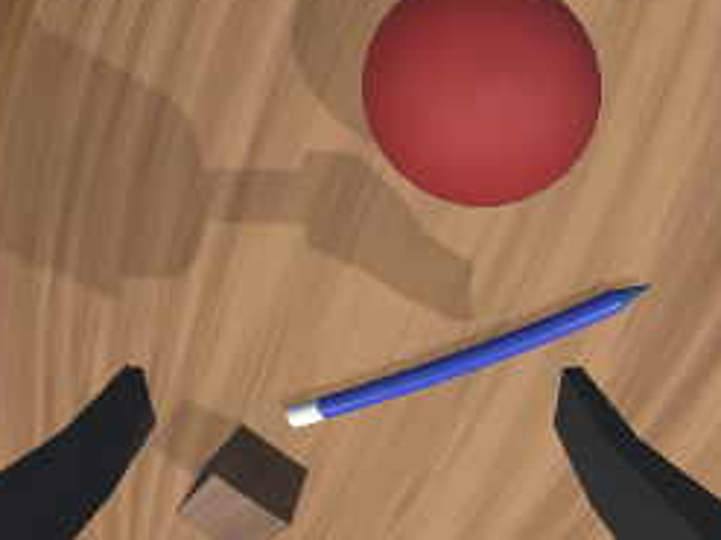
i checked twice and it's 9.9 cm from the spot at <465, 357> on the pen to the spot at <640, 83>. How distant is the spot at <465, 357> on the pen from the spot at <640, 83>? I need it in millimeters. 99
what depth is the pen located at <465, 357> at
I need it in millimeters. 151
